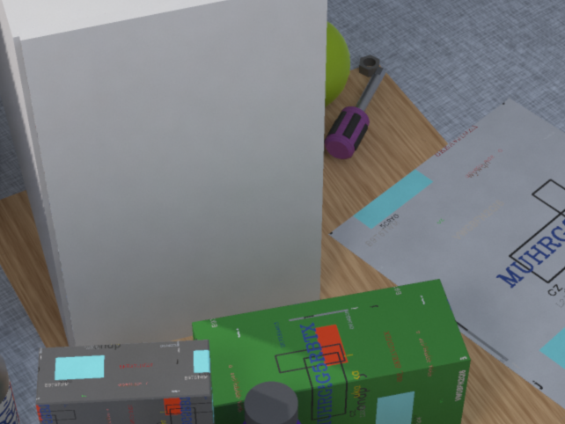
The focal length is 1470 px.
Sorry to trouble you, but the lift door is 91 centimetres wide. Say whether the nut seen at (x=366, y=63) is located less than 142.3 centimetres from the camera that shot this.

yes

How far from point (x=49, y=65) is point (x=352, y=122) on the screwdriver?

approx. 36.6 centimetres

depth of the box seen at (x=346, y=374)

approx. 88 centimetres

